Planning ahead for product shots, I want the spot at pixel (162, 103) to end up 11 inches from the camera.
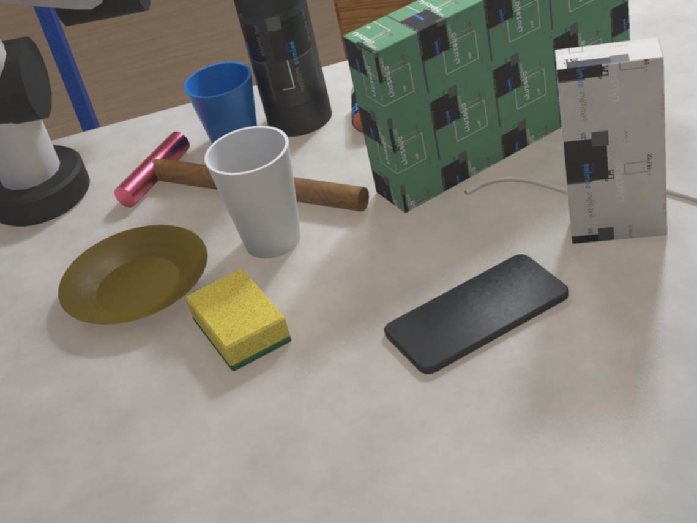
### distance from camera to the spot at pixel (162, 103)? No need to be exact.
133 inches

